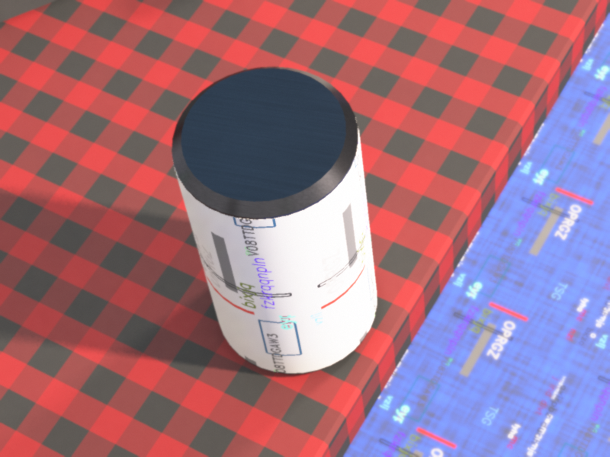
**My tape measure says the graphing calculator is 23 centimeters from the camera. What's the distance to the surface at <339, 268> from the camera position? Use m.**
0.556

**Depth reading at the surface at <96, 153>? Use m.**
0.683

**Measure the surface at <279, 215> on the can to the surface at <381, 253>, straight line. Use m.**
0.134

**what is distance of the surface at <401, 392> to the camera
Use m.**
1.476

